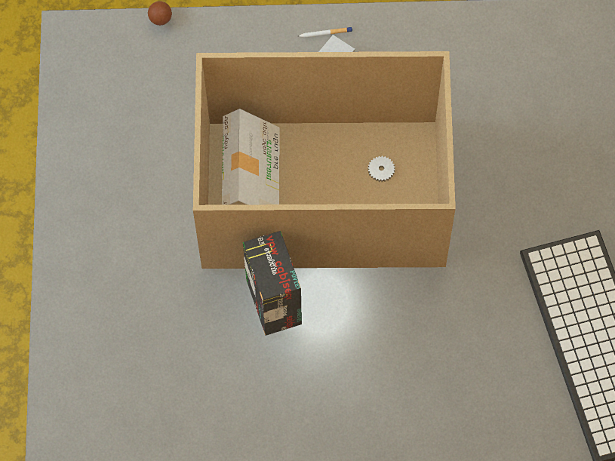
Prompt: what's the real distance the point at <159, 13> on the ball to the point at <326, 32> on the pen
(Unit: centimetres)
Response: Estimated: 27 cm.

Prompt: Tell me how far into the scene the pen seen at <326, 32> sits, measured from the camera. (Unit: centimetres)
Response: 301 cm from the camera.

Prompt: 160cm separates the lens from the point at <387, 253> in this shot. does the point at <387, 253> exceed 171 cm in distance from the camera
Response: no

